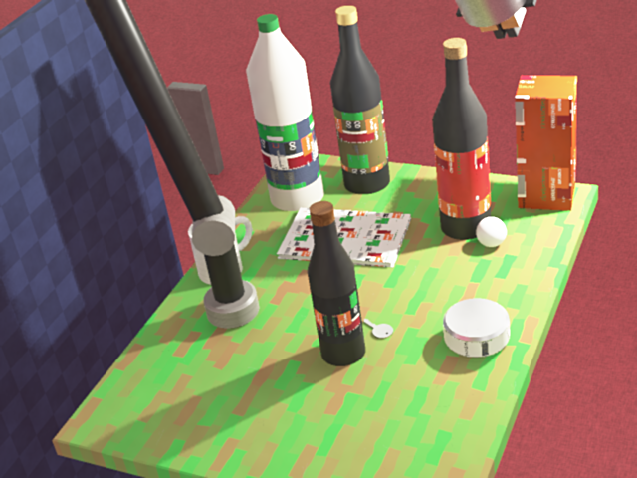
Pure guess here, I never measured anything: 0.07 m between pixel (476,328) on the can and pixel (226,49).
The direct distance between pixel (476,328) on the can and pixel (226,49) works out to 2.98 m.
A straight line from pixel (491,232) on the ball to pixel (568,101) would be 0.21 m long.
